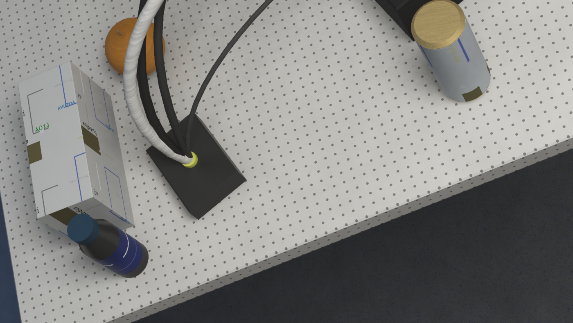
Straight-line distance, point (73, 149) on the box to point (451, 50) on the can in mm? 420 mm.
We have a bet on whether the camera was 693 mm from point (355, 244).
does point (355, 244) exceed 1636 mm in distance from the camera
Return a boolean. True
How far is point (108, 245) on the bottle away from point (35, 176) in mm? 121 mm.
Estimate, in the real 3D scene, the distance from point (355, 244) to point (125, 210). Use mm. 831 mm.
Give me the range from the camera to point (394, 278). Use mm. 2026 mm.
